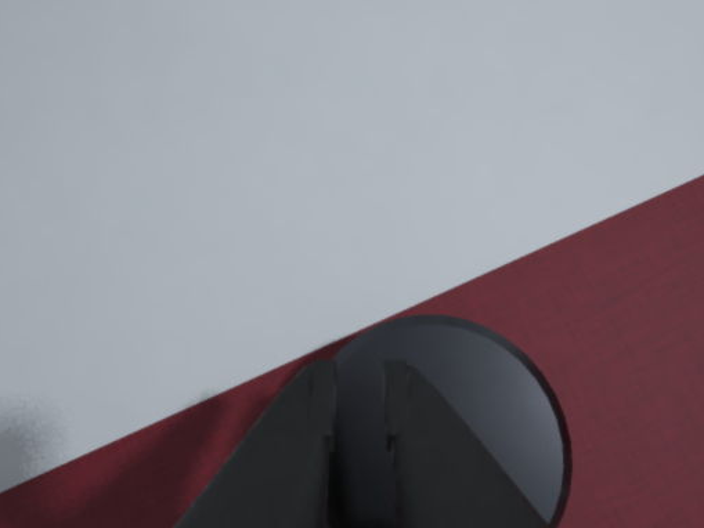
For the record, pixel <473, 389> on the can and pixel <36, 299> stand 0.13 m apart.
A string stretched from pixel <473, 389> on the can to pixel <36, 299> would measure 0.13 m.
